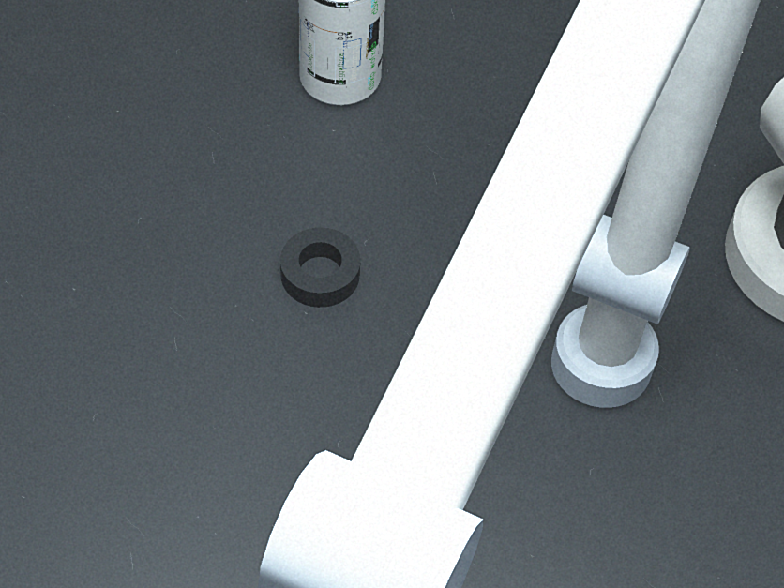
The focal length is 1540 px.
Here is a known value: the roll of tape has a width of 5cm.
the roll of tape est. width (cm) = 5
